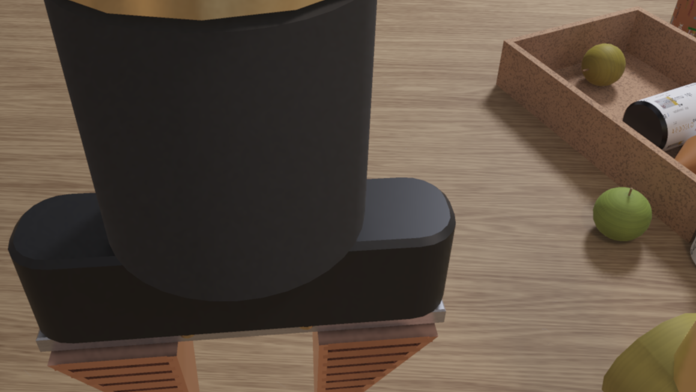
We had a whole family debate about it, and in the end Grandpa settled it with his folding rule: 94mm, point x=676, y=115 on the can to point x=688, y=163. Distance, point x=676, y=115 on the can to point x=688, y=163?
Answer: 94mm
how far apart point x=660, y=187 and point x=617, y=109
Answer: Approx. 270mm
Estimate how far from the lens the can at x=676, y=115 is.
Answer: Approx. 1030mm
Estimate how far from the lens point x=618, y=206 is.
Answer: Approx. 902mm
